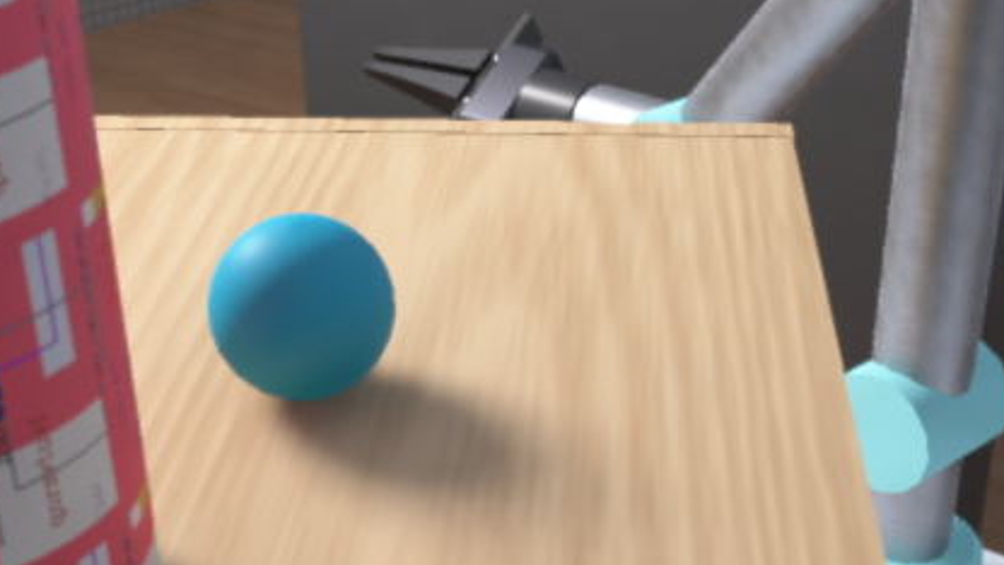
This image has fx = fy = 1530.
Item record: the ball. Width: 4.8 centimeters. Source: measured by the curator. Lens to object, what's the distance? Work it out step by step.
Physical size: about 4.8 cm, as given
Edges: (208, 306), (394, 306)
Size in pixels = 394 - 208 = 186 px
Depth = focal length * physical size / size in pixels = 1530 * 4.8 / 186 = 39.5 cm
